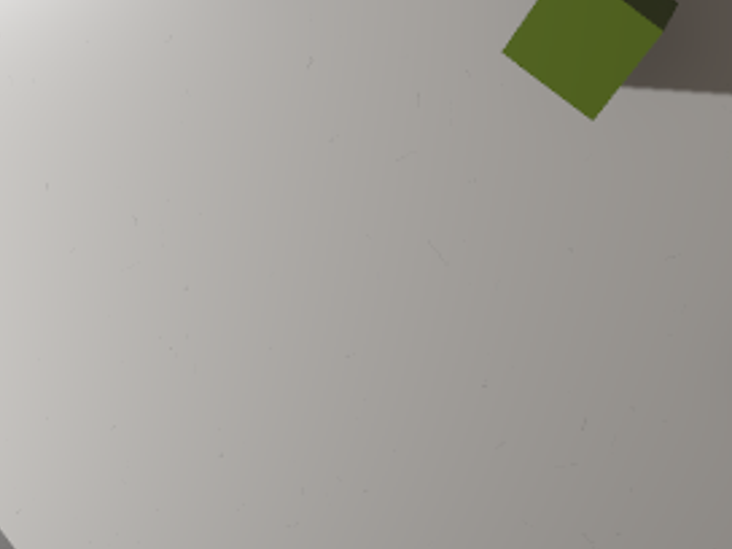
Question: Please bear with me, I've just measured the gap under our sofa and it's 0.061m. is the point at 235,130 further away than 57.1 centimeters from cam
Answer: nope

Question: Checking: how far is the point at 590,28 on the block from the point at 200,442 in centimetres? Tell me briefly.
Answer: Roughly 34.6 centimeters.

